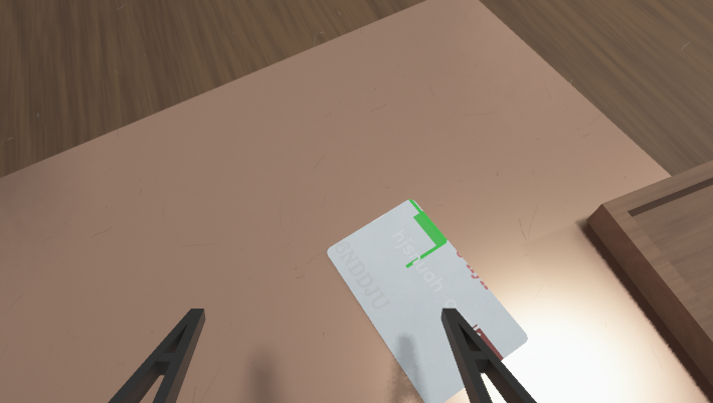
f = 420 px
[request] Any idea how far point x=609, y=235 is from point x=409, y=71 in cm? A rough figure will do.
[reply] ~15 centimetres
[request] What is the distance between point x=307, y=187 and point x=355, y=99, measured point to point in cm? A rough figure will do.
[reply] ~7 centimetres
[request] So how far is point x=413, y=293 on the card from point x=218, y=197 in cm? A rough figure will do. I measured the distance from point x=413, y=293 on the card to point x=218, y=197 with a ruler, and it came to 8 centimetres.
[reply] 8 centimetres
